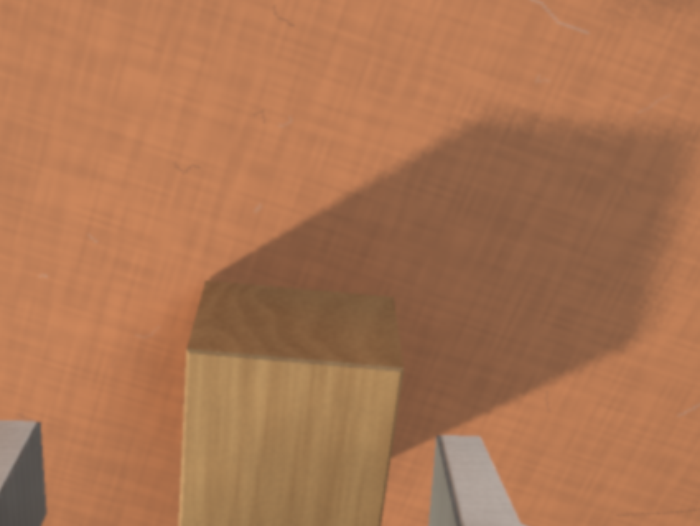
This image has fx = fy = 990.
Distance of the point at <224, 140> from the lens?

20.6 cm

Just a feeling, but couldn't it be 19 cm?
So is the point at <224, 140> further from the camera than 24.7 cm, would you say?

no

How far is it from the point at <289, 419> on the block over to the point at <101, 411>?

5.9 cm

